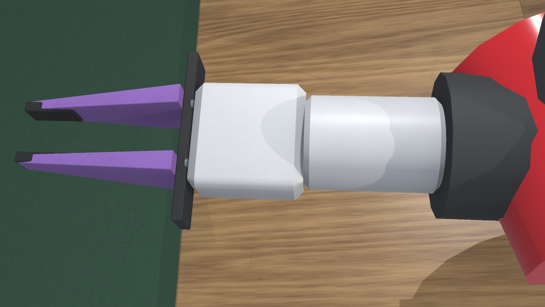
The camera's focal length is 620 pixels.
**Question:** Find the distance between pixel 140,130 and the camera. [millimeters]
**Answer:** 1503 mm, roughly.

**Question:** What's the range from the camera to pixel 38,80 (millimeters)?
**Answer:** It's roughly 1643 mm from the lens.

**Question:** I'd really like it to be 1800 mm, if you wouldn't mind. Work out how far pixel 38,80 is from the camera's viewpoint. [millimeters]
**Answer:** Estimated at 1643 mm.

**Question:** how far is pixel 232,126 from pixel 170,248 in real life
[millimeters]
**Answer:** Approximately 1065 mm.

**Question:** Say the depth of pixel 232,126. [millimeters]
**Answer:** Depth: 332 mm.

